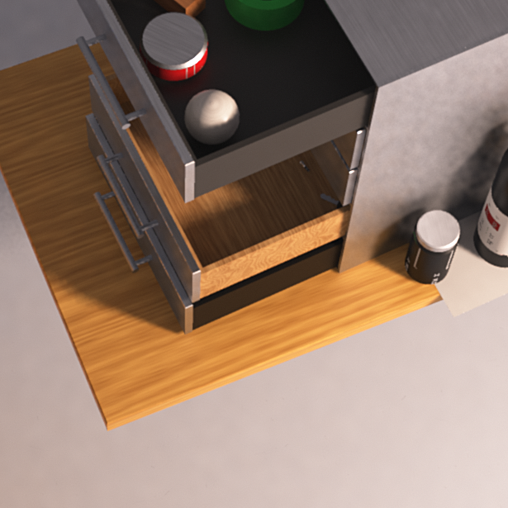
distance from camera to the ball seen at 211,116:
1.96 meters
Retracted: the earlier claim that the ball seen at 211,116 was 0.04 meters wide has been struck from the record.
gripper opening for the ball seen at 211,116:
0.06 meters
